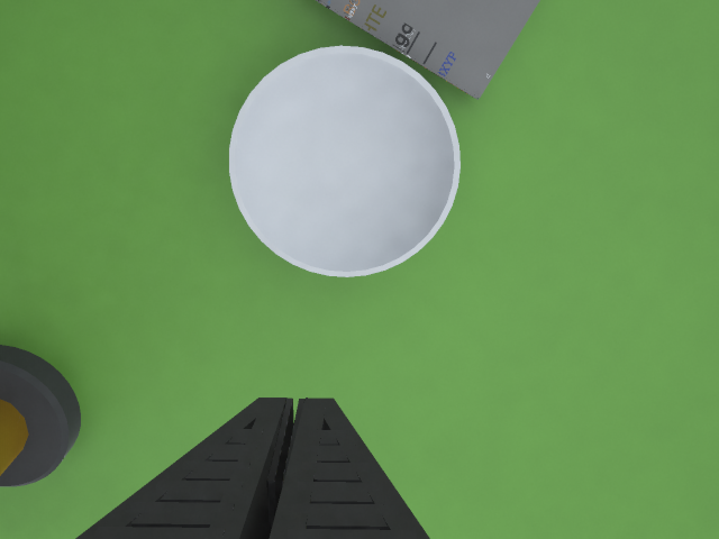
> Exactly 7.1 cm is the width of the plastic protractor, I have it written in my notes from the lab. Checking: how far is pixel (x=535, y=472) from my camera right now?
40.3 cm
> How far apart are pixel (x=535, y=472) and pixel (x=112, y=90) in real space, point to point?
33.7 cm
